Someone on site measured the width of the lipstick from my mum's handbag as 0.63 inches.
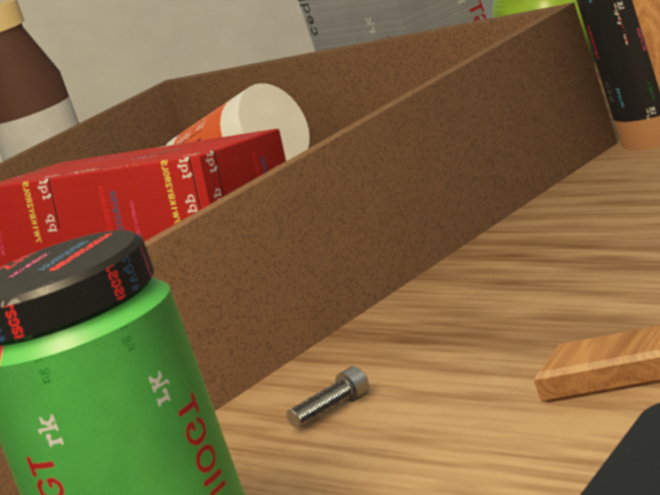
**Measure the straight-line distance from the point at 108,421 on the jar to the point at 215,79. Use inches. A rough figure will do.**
24 inches

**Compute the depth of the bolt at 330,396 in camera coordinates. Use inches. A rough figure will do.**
35 inches

